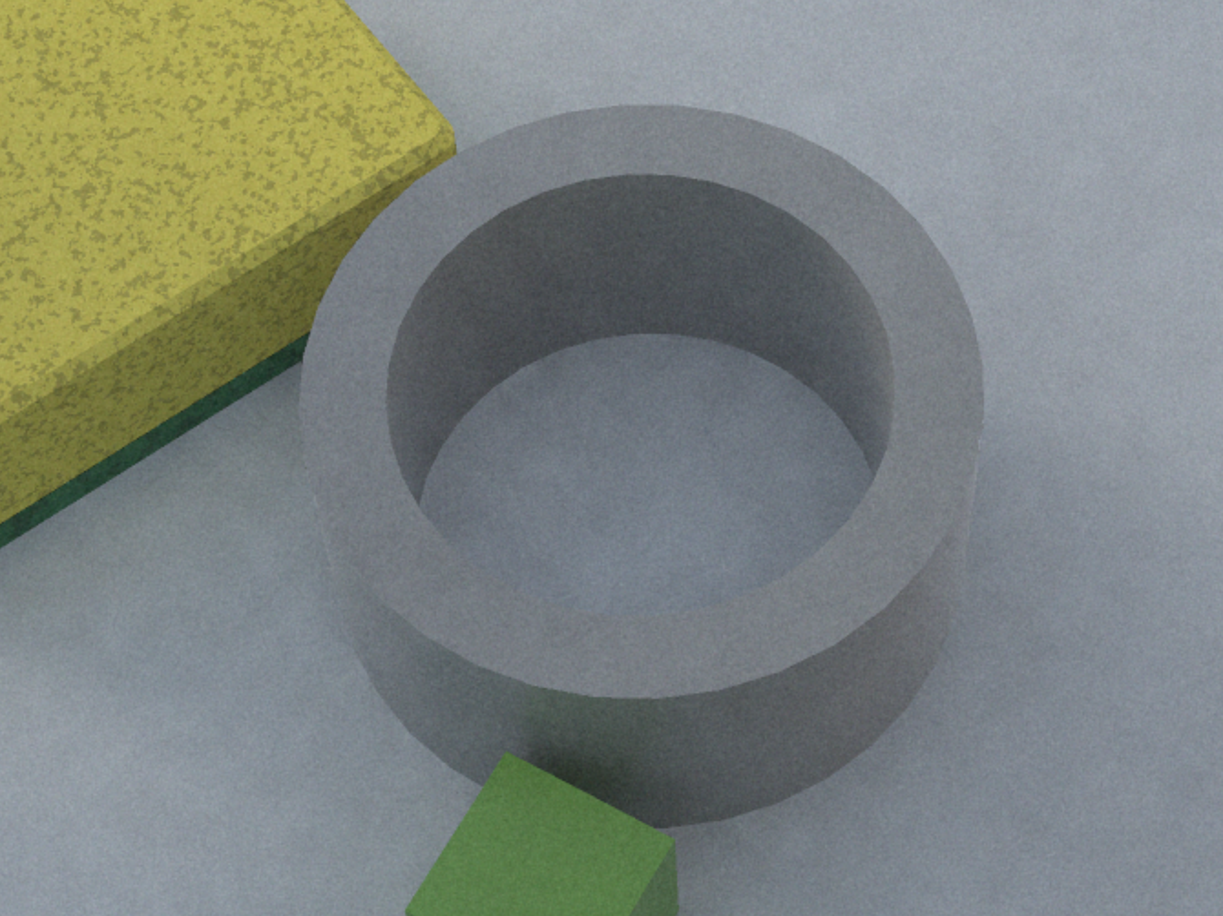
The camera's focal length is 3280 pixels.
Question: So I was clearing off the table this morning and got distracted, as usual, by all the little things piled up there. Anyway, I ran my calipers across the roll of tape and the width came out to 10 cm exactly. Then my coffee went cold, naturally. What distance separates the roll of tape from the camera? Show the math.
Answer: Real span: about 10.0 cm (given)
Edge pixels: (301, 421), (971, 504)
Span in pixels = sqrt((971 - 301)^2 + (504 - 421)^2) = 675 px
Distance = focal length * real span / span in pixels = 3280 * 10.0 / 675 = 48.6 cm
